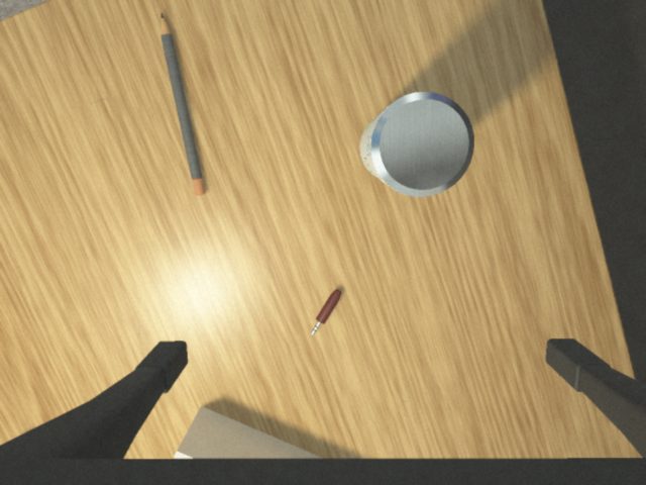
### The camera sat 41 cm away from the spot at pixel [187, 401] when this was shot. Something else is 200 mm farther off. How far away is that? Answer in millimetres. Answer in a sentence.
It works out to 610 mm.

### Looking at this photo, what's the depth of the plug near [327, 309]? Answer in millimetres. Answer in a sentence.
The camera is 379 mm from the plug near [327, 309].

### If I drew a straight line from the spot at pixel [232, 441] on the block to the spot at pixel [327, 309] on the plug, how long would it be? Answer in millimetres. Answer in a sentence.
I get 137 mm.

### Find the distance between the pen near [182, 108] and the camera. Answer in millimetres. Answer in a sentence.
It's 352 mm away.

